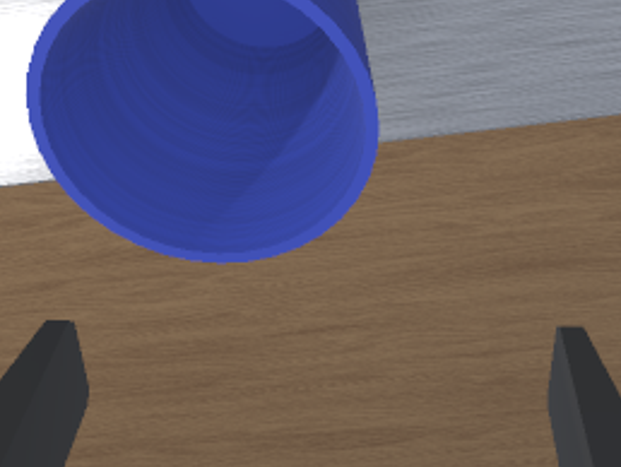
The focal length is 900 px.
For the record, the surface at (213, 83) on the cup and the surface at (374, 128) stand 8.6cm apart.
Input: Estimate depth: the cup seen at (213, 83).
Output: 26.7cm
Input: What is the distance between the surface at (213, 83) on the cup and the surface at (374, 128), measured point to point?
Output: 8.6cm
